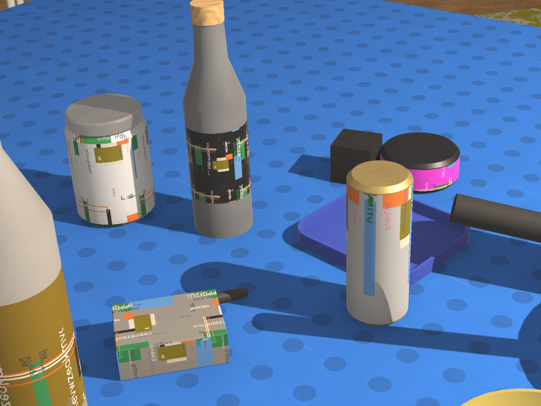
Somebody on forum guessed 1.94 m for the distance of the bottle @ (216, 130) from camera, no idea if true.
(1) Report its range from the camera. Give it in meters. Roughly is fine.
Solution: 0.84 m
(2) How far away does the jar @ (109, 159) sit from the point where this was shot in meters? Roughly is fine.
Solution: 0.89 m
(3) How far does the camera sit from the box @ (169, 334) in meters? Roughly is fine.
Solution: 0.72 m
